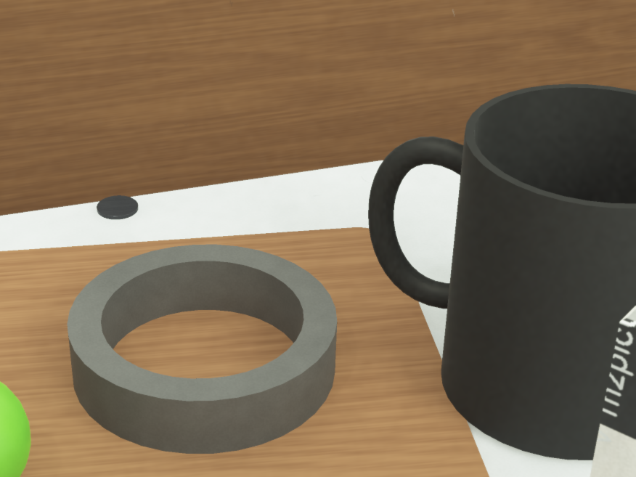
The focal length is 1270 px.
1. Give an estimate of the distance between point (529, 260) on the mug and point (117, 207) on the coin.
23.9 cm
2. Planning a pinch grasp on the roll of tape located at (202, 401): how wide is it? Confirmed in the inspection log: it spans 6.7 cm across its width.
6.7 cm
